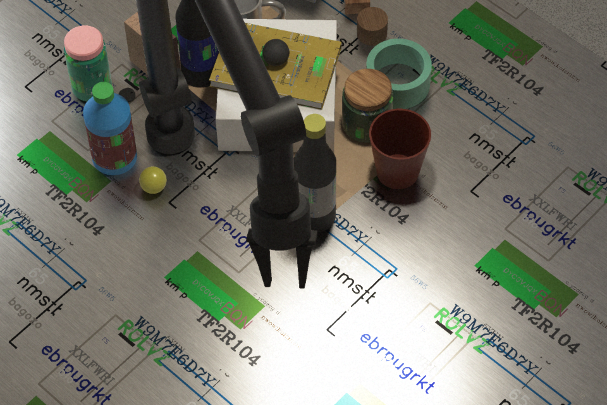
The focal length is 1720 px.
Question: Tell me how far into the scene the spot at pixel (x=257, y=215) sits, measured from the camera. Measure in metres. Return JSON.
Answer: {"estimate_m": 2.07}

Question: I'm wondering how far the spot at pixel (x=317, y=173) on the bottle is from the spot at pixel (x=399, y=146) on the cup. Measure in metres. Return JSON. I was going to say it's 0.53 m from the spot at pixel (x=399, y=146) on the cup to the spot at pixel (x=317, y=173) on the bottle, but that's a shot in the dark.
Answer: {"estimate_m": 0.22}

